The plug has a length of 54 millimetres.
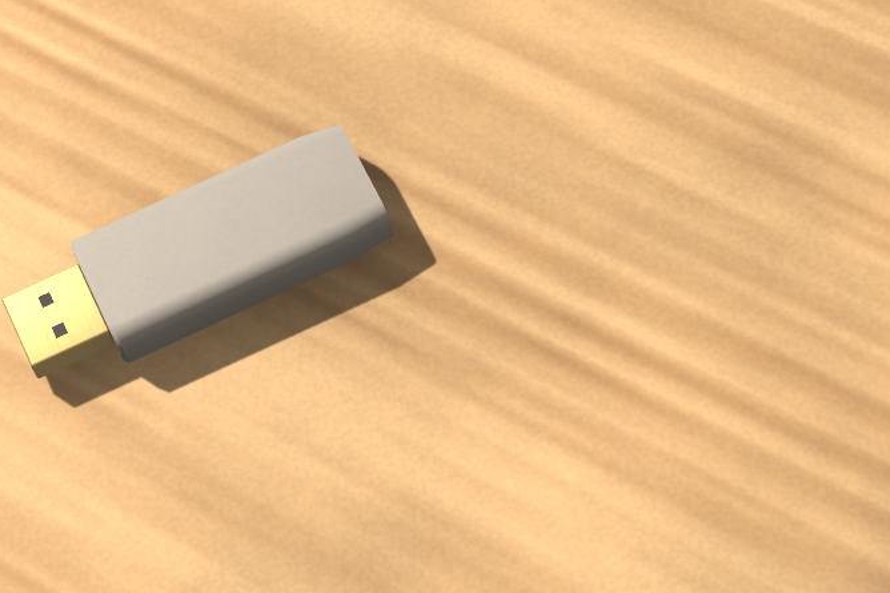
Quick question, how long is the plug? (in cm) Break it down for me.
Real size ~ 5.4 cm (from the question)
So the length is 5.4 cm.
